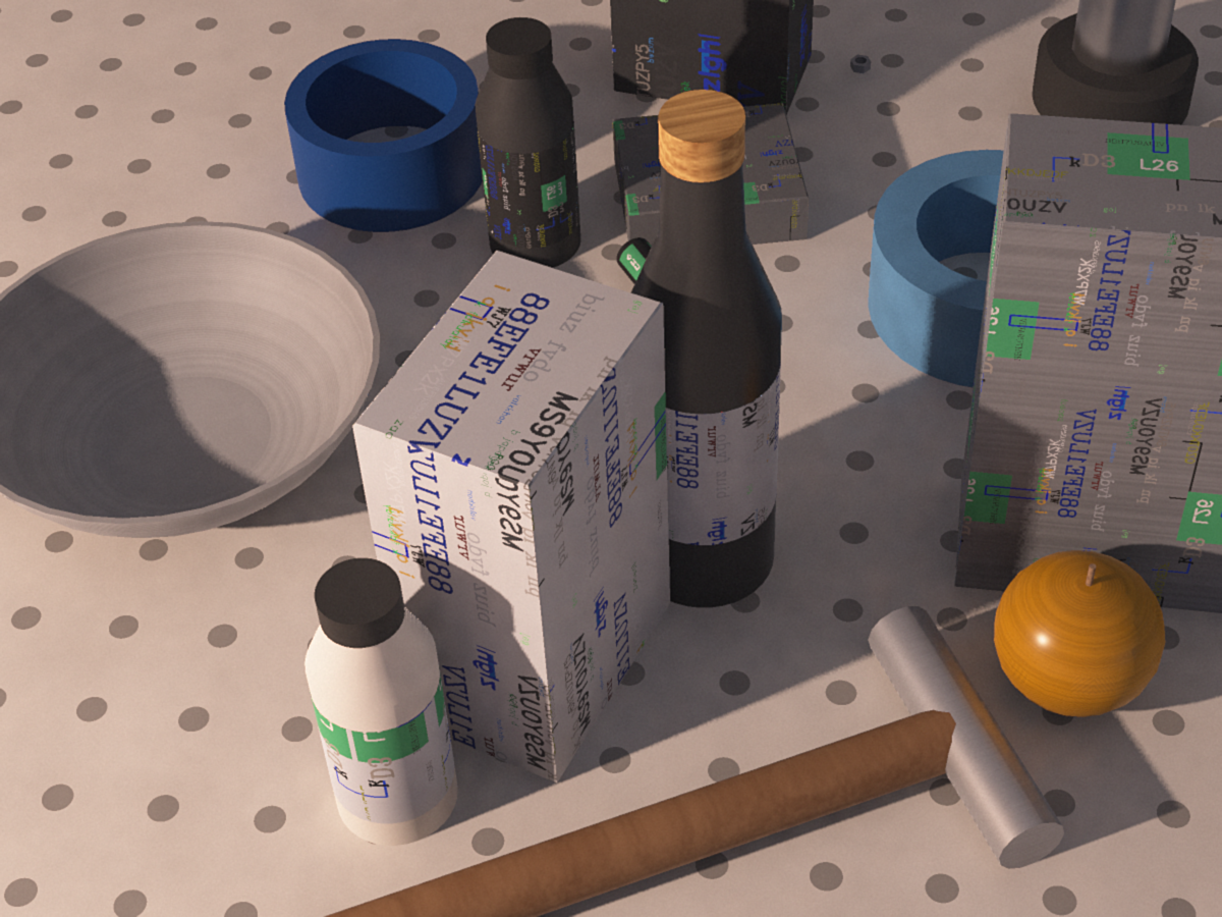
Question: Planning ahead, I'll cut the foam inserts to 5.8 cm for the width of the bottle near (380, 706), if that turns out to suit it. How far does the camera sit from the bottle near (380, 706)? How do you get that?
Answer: Actual size ≈ 4.6 cm
Endpoints: (315, 711), (442, 690)
Apparent size = √((442 - 315)² + (711 - 690)²) = 129 px
Focal length ≈ 2050 px
Depth = focal length · actual size / apparent size = 2050 · 4.6 / 129 = 73.1 cm
